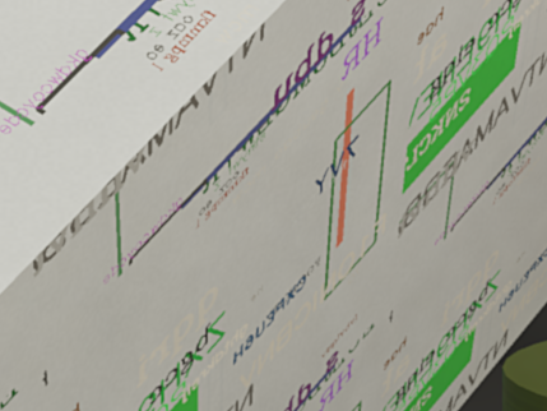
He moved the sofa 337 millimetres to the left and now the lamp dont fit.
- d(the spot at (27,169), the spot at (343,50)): 61 millimetres
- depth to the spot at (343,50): 366 millimetres
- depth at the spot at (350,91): 376 millimetres
